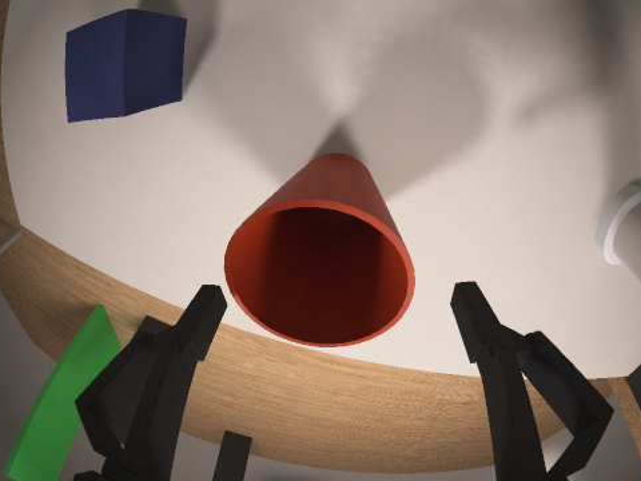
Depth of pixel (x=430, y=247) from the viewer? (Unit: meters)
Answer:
0.223 m from the camera.
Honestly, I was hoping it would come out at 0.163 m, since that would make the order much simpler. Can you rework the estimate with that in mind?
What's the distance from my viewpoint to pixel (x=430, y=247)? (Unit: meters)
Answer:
Roughly 0.223 m from the viewpoint.
